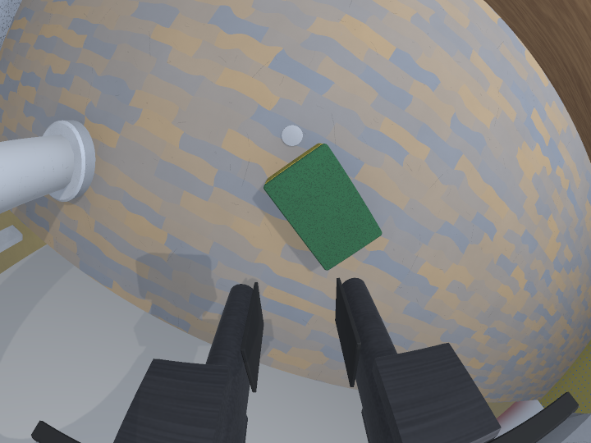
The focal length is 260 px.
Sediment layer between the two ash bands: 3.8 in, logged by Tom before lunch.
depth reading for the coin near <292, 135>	8.4 in.
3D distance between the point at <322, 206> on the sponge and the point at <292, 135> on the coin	2.7 in.
